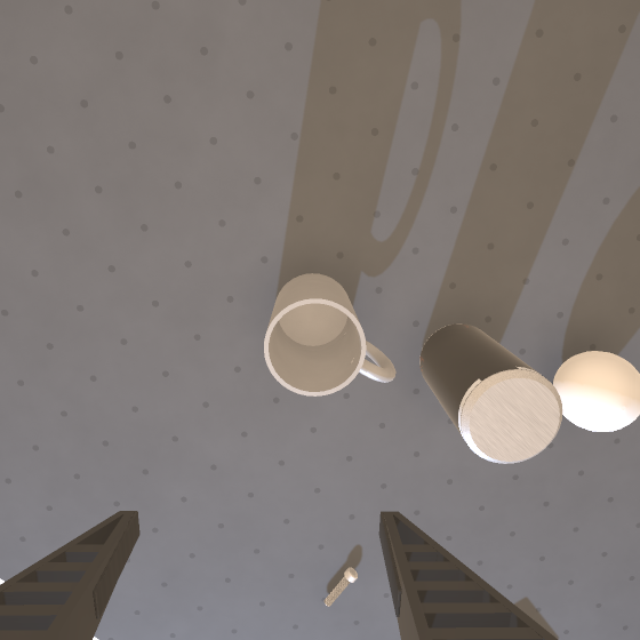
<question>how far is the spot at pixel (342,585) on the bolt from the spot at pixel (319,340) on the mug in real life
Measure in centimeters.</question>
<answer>25.2 centimeters</answer>
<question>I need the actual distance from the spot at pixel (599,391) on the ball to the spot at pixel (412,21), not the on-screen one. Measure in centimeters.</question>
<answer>31.5 centimeters</answer>
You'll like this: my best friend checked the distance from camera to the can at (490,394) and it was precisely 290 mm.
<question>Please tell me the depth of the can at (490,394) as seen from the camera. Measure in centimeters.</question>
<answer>29 centimeters</answer>
